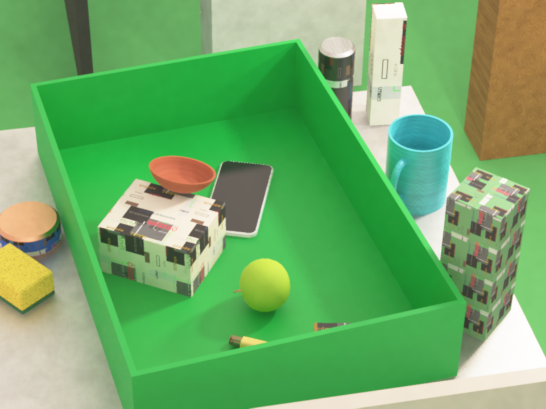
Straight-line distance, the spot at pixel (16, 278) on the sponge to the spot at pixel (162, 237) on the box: 0.19 m.
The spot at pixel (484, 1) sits 3.45 m from the camera.
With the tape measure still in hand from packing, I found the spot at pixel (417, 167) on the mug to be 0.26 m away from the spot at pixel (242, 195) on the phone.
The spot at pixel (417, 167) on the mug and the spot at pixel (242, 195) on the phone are 0.26 m apart.
